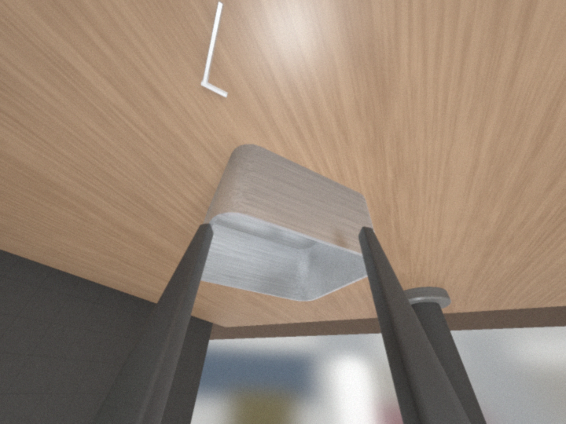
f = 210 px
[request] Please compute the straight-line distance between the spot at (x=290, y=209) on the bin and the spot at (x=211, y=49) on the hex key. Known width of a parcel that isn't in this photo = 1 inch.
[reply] 4 inches.
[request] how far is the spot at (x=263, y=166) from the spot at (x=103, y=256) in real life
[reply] 13.2 inches.
